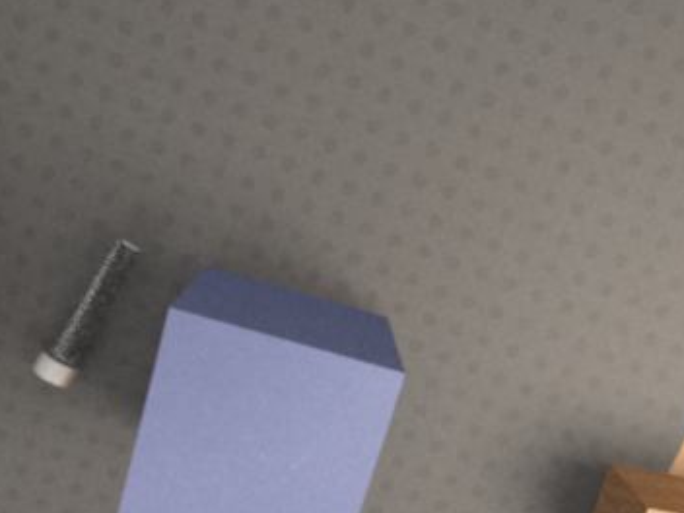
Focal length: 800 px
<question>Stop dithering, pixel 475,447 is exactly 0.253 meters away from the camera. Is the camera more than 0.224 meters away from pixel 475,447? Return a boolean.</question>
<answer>True</answer>
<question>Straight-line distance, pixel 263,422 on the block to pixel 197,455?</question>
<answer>0.018 meters</answer>
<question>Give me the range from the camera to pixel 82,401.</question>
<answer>0.248 meters.</answer>
